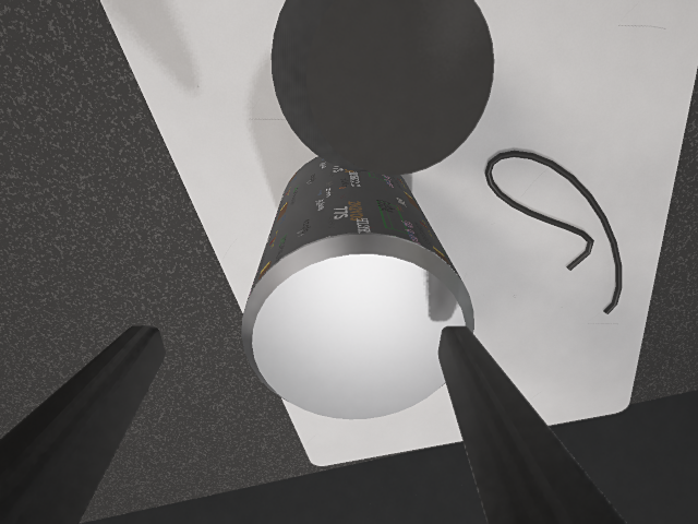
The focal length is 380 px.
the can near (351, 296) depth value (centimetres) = 11
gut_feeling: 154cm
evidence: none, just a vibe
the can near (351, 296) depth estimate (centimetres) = 11
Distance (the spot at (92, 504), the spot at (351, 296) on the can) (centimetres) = 39
